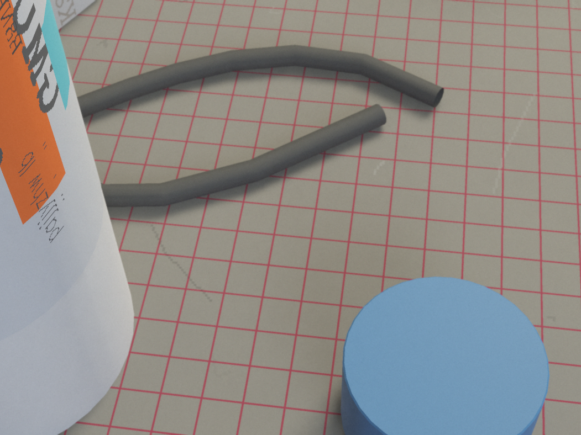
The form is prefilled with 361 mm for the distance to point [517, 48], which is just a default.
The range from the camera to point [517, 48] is 272 mm.
